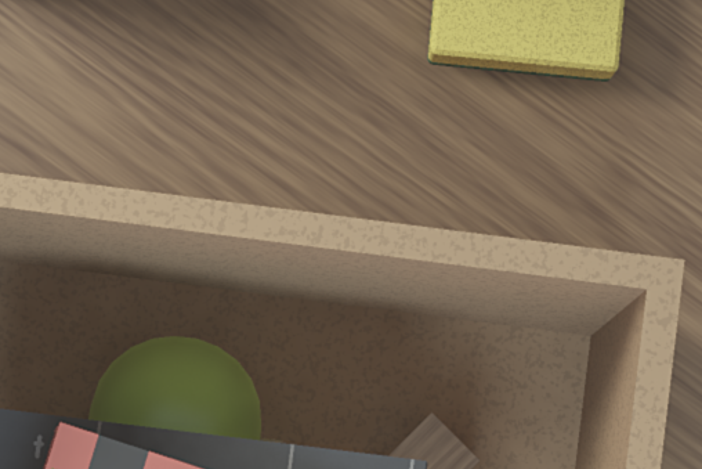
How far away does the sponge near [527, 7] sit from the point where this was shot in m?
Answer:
1.52 m
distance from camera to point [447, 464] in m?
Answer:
1.49 m
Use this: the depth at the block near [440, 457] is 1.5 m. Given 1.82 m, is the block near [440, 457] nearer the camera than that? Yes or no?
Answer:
Yes
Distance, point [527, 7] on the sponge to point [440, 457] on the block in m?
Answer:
0.21 m
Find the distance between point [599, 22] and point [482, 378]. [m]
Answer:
0.17 m
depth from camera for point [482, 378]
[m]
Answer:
1.54 m
